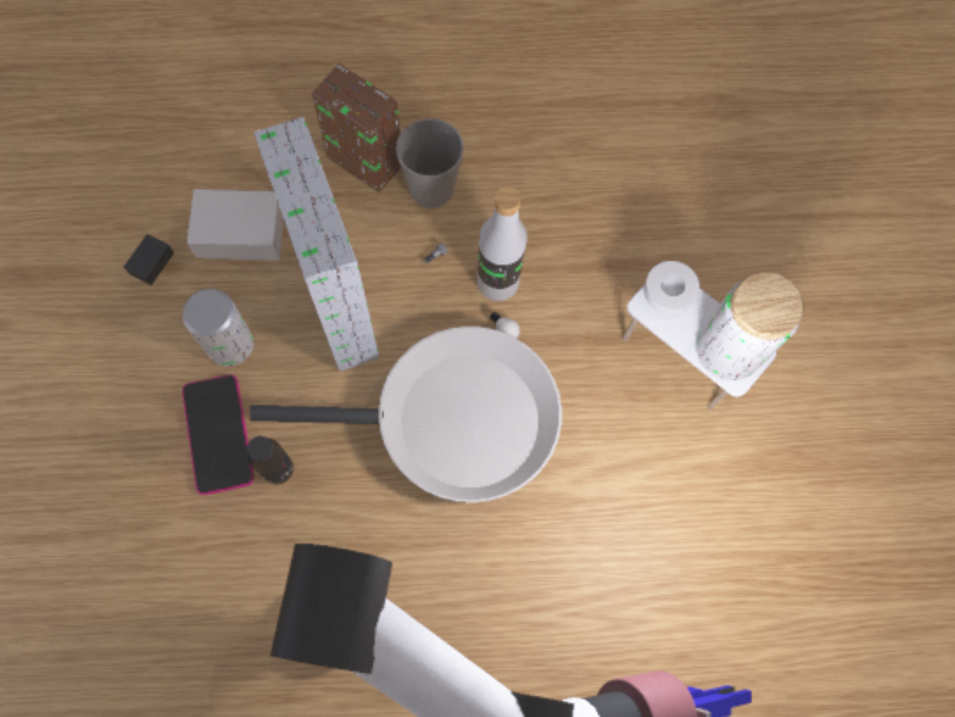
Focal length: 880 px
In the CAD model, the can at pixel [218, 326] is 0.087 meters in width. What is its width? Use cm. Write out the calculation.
Actual size = 8.7 cm (given)
Answer: 8.7 cm
